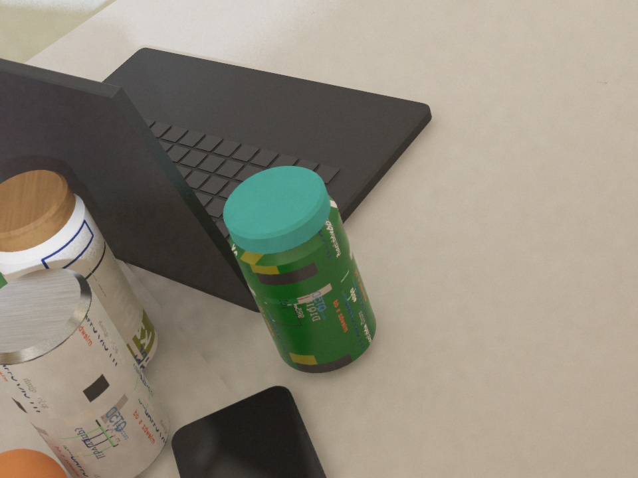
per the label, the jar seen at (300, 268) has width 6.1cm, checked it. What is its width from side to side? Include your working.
True size: about 6.1 cm (as stated)
Answer: 6.1 cm
